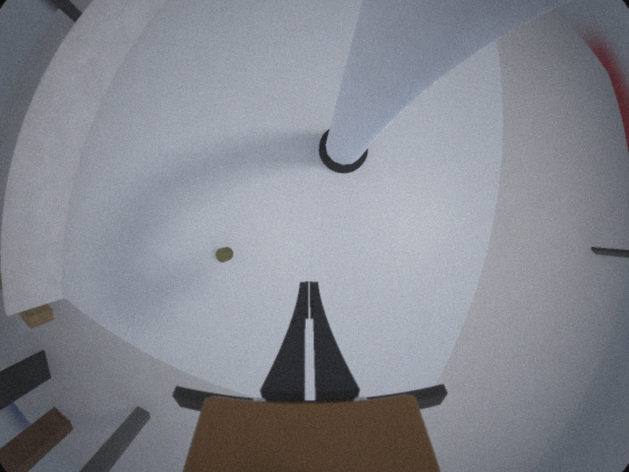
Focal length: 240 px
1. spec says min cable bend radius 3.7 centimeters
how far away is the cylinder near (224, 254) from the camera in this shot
~40.1 centimeters
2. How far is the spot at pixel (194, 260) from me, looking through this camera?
~42.6 centimeters
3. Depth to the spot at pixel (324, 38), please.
~41.9 centimeters
